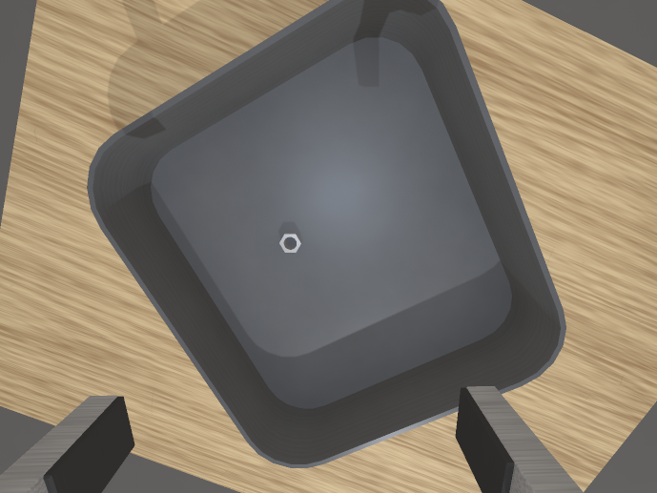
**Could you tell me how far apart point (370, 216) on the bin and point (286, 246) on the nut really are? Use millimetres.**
61 millimetres.

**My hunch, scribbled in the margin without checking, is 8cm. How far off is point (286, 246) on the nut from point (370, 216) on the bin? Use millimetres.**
61 millimetres.

